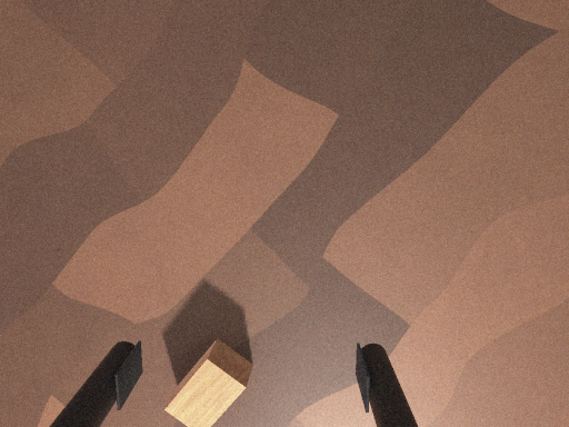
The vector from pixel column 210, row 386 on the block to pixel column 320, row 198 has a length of 112 millimetres.
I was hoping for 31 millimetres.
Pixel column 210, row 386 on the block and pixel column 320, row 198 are 112 millimetres apart.
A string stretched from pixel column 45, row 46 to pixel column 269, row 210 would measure 134 millimetres.
